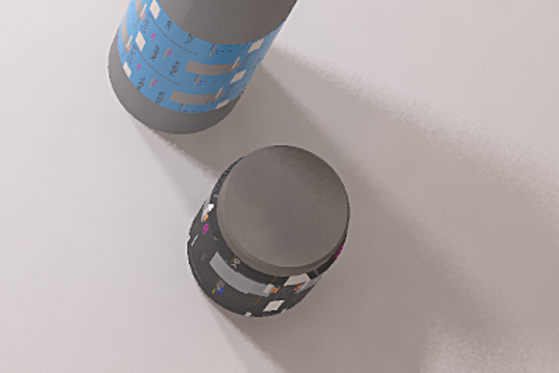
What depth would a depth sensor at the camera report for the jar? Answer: 5.1 feet
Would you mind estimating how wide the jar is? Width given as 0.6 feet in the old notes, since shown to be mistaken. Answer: 0.3 feet
